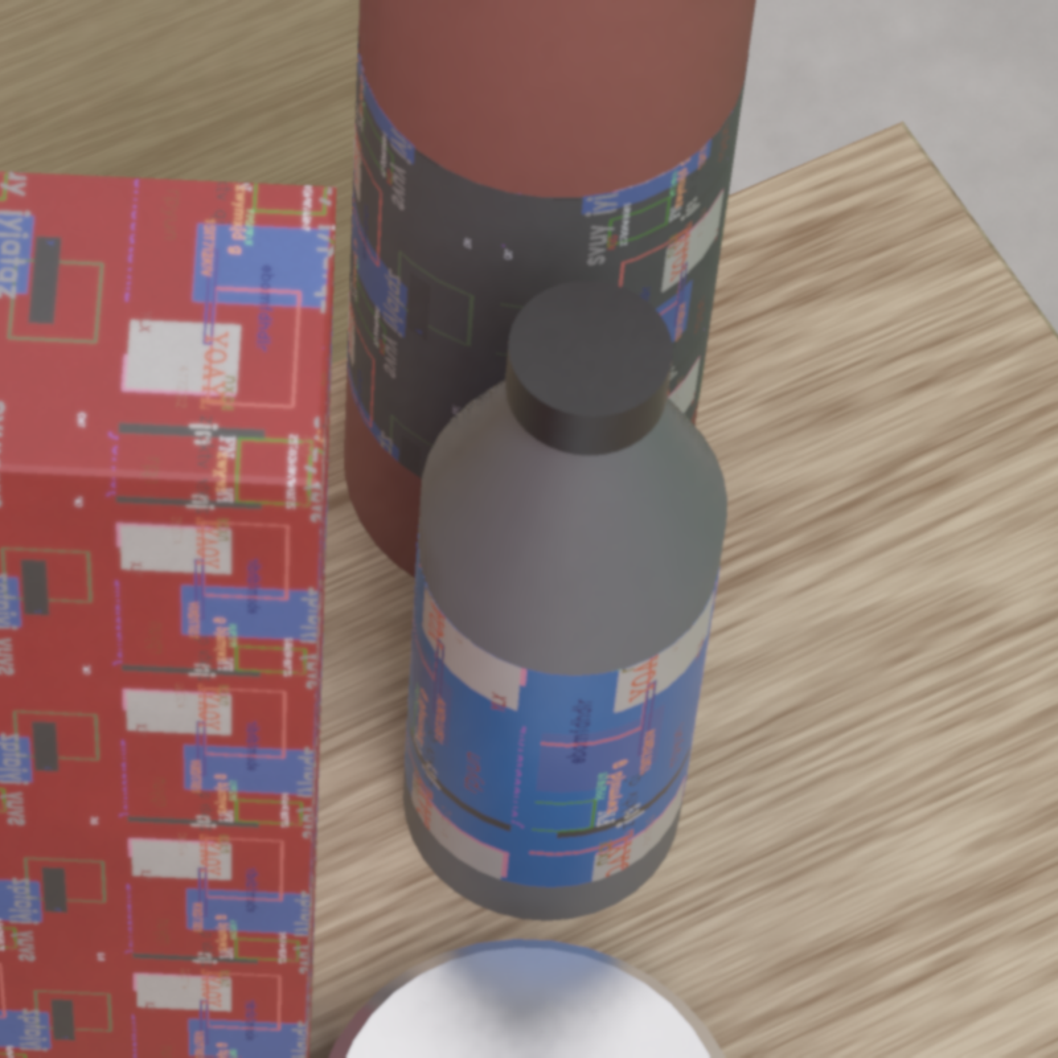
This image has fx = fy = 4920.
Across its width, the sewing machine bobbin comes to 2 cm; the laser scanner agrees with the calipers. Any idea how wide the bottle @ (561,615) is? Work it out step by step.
Distance from the camera ≈ 94.6 cm
Endpoints: (415, 590), (712, 611)
Size in pixels = sqrt((712 - 415)^2 + (611 - 590)^2) = 298 px
Real size = distance from the camera * size in pixels / focal length = 94.6 * 298 / 4920 = 5.7 cm
